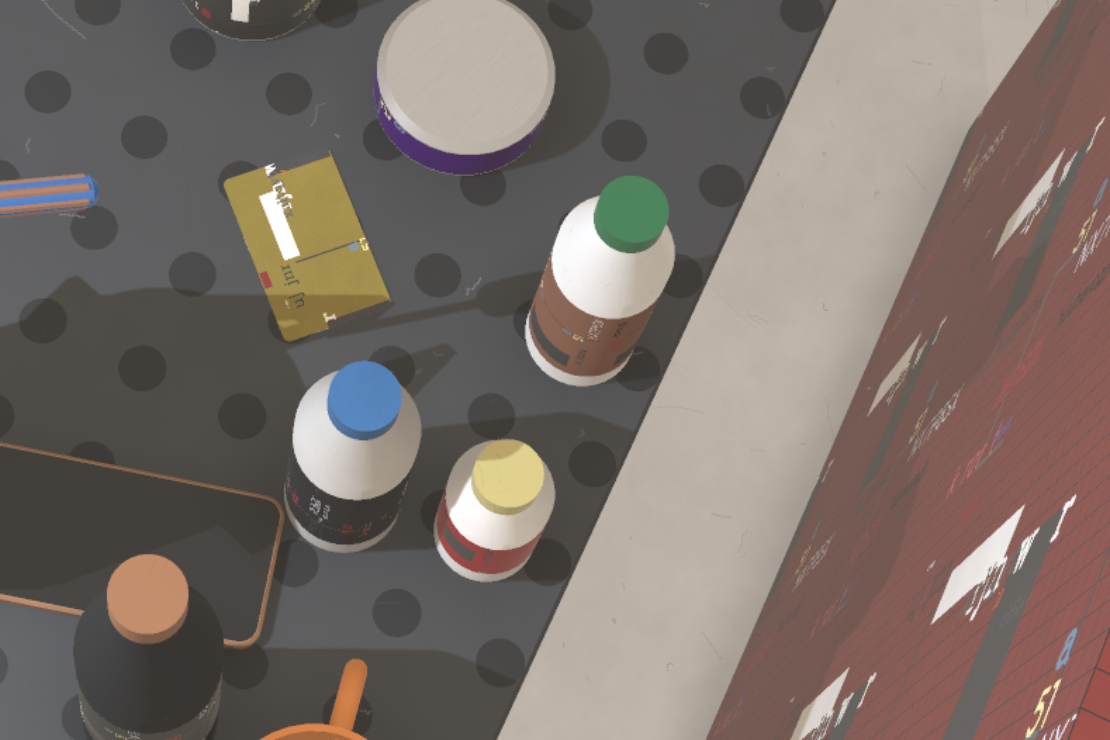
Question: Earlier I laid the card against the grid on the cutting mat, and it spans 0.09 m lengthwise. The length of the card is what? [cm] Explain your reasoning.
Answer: Physical size ≈ 9.0 cm (from the question)
Answer: 9.0 cm
